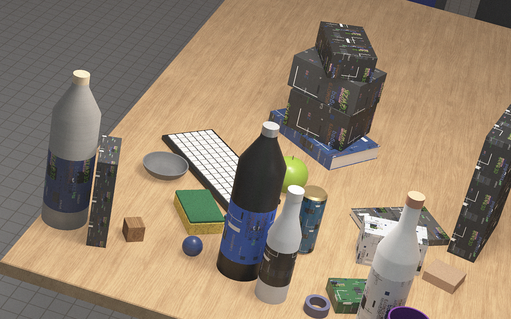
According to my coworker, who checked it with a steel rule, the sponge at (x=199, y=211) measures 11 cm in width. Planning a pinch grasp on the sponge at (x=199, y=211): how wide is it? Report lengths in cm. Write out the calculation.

True size = 11.0 cm (given)
So the width is 11.0 cm.
